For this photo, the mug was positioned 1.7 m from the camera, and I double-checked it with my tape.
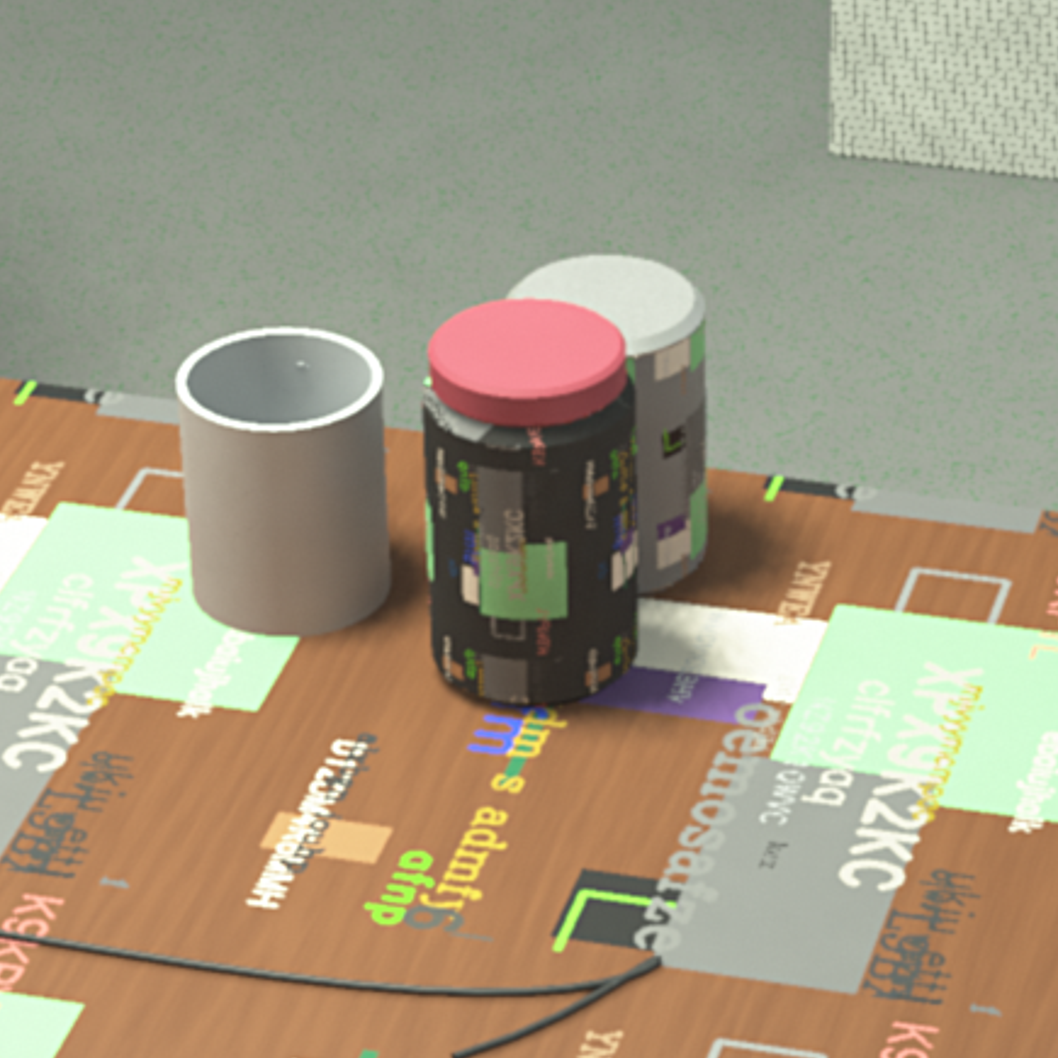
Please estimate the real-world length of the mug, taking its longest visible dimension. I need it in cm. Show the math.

Distance from the camera ≈ 170.0 cm (your figure)
Opposite edges: (277, 329), (290, 635)
Size in the image = sqrt((290 - 277)^2 + (635 - 329)^2) = 306 px
Focal length ≈ 5240 px
Real size = distance from the camera * size in the image / focal length = 170.0 * 306 / 5240 = 9.9 cm
